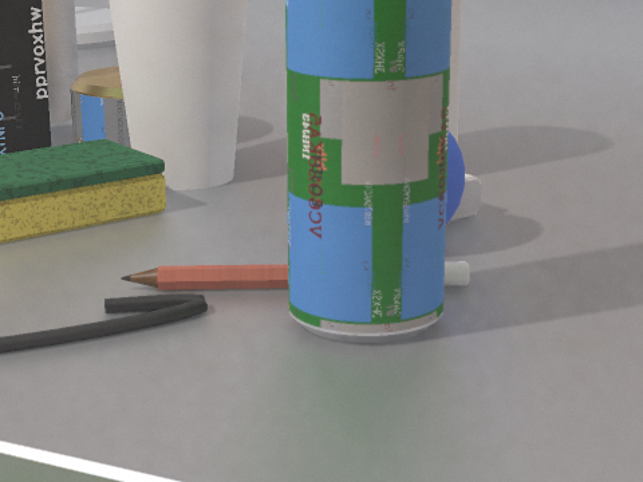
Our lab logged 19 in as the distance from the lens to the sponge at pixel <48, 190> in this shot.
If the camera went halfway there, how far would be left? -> 9.5 in
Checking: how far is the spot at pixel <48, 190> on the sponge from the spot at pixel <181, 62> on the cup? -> 3.2 in
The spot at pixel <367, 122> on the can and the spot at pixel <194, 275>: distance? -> 3.7 in
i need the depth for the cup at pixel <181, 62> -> 20.8 in
